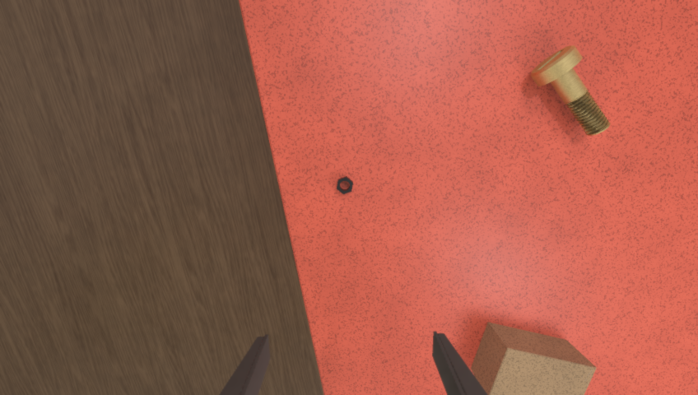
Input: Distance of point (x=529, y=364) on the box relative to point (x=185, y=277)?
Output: approximately 1144mm
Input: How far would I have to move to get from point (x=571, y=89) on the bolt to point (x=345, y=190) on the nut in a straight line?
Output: approximately 229mm
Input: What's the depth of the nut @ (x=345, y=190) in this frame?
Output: approximately 311mm
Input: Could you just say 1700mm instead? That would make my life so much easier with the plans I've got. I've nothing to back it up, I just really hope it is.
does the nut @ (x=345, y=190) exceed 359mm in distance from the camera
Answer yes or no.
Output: no
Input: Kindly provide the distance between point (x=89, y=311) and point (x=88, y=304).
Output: approximately 31mm
